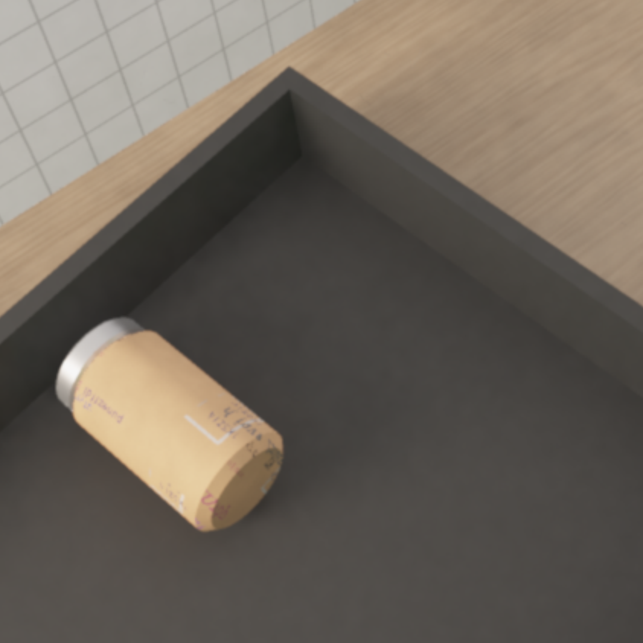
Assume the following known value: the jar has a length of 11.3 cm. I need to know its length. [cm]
11.3 cm
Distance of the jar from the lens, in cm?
61 cm
